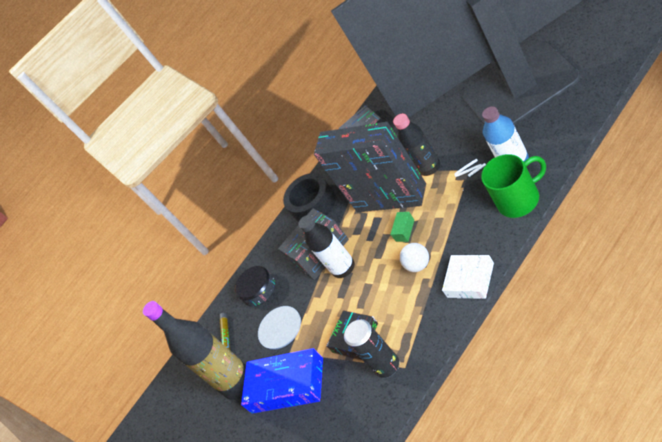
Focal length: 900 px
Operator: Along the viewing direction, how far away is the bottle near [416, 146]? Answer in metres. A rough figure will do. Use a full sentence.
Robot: The z-distance from the camera to the bottle near [416, 146] is 1.9 m.
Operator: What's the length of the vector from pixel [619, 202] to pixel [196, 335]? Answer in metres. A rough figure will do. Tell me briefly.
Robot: Straight-line distance, pixel [619, 202] to pixel [196, 335]: 1.5 m.
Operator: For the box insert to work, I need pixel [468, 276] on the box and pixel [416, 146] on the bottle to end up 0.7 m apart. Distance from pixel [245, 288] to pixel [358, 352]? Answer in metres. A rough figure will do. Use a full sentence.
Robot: Pixel [358, 352] and pixel [245, 288] are 0.4 m apart.
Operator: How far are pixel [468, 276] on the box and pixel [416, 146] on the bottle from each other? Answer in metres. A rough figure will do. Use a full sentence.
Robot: From pixel [468, 276] on the box to pixel [416, 146] on the bottle it is 0.3 m.
